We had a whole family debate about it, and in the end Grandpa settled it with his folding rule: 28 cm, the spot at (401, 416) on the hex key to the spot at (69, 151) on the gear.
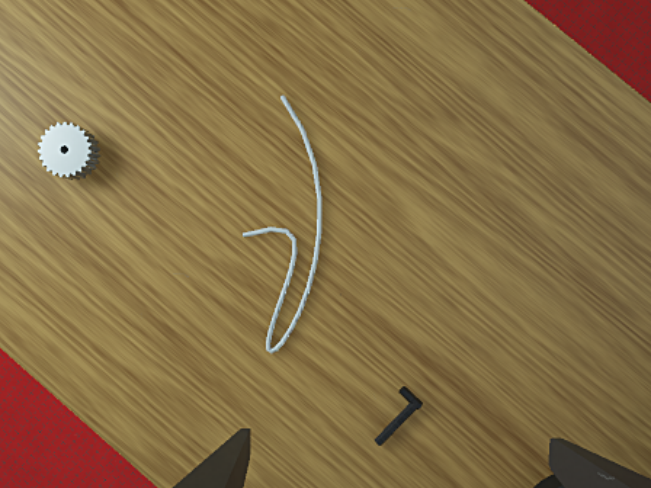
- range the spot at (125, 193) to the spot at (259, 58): 12.9 cm
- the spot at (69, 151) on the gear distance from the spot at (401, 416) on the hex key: 28 cm
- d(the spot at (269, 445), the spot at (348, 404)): 6 cm
